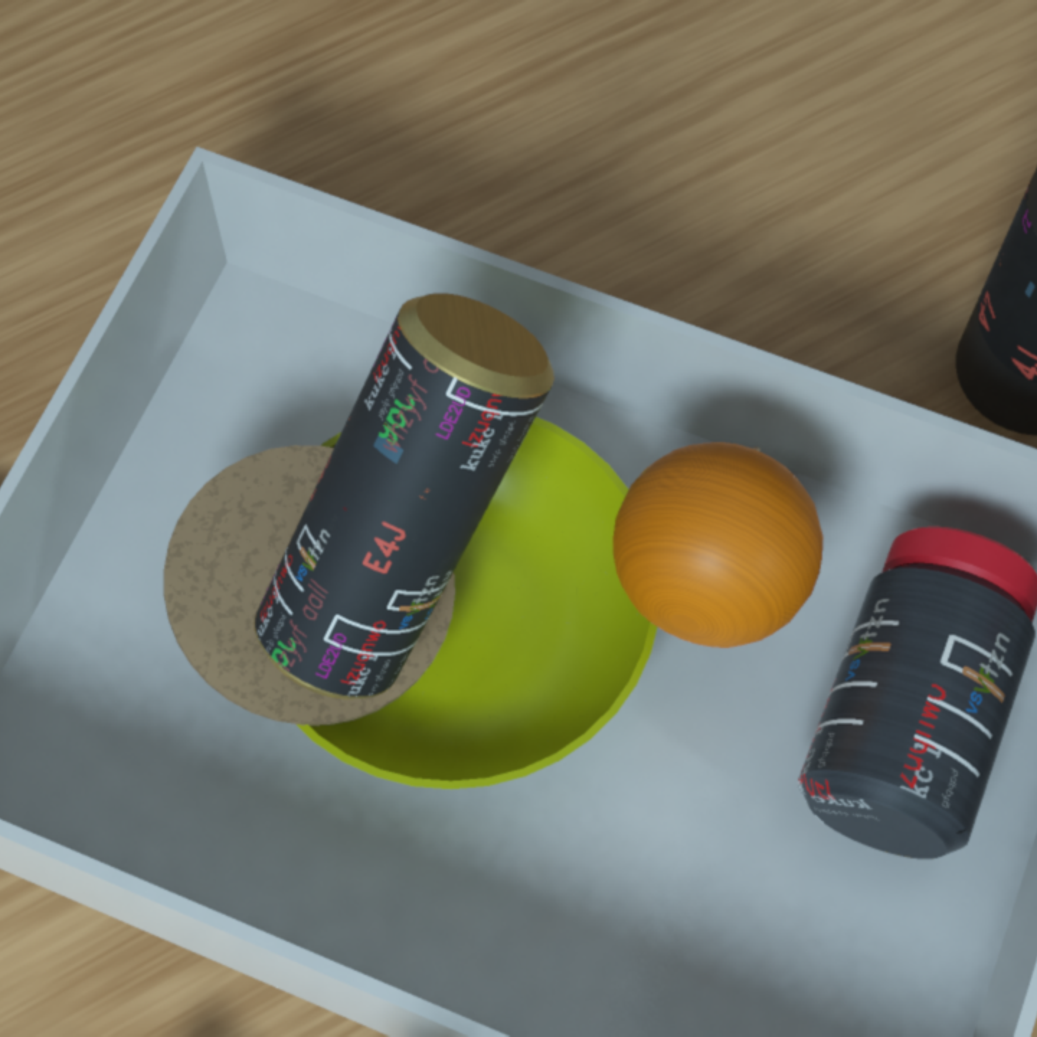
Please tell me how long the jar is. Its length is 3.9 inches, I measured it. 3.9 inches
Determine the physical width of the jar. 2 inches
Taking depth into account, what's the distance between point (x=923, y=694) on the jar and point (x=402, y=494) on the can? 6.5 inches
